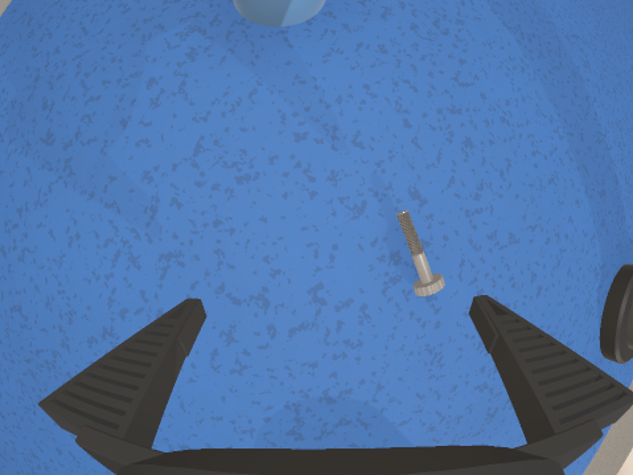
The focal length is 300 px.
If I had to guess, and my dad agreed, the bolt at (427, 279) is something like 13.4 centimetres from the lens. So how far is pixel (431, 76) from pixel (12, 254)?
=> About 25.1 centimetres apart.
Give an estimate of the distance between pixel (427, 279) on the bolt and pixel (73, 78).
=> My estimate is 21.1 centimetres.
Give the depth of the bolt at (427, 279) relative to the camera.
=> The bolt at (427, 279) sits about 12.6 centimetres away.
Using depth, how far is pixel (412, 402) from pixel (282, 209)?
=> ~11.9 centimetres
